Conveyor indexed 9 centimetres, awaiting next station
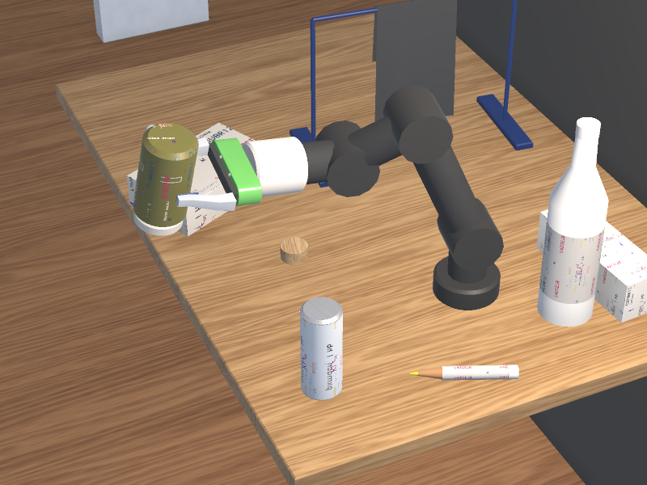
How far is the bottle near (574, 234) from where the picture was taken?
185 centimetres.
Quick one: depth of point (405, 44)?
219 centimetres.
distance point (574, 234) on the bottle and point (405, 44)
49 centimetres.
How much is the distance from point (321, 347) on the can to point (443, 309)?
27 centimetres.
